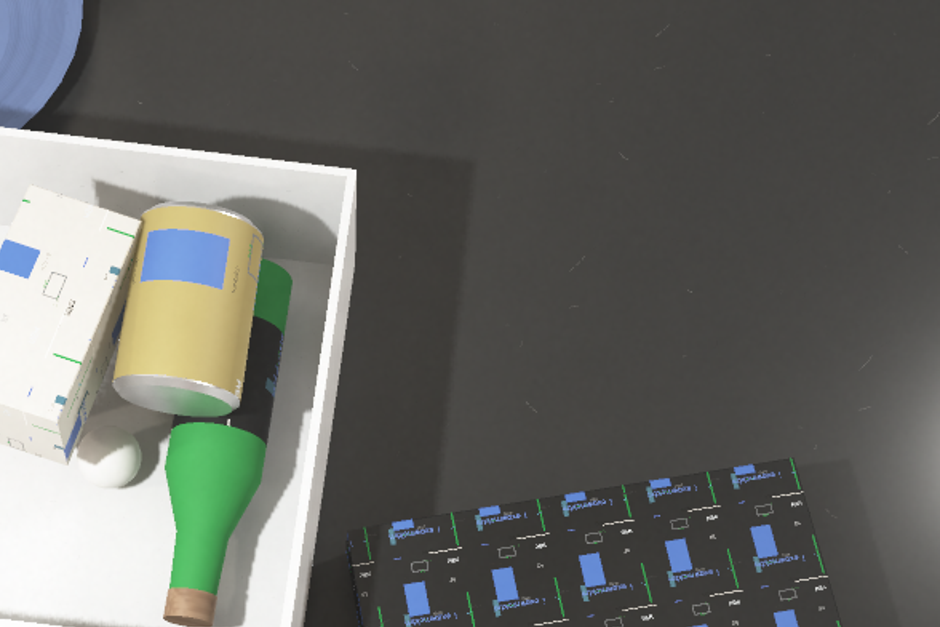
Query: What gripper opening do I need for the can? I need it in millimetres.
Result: 72 mm.
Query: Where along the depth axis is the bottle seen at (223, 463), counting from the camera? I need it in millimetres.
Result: 806 mm.
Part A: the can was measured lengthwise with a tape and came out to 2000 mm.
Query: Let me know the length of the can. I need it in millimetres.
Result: That 2000 mm doesn't fit this picture. I'd estimate 123 mm.
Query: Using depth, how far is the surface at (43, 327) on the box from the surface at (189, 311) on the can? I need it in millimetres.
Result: 80 mm.
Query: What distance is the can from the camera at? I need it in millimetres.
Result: 753 mm.
